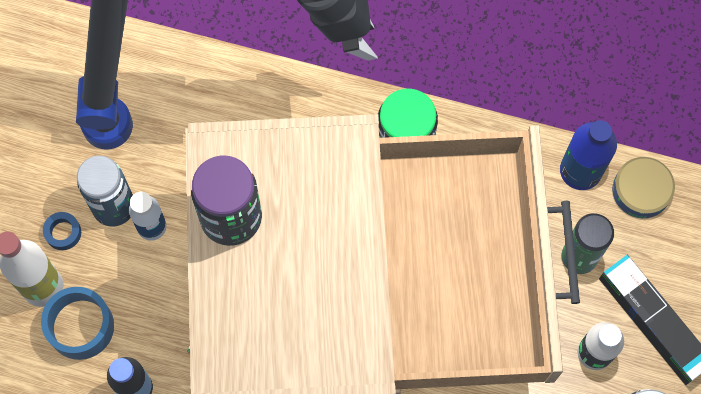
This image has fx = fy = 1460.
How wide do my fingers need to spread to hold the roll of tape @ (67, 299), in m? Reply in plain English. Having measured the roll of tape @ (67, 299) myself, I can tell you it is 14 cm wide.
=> 0.14 m
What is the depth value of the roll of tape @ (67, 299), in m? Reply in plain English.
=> It's 2.81 m away.
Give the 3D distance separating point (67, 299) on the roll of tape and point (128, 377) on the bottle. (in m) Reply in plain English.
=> It comes to 0.28 m.
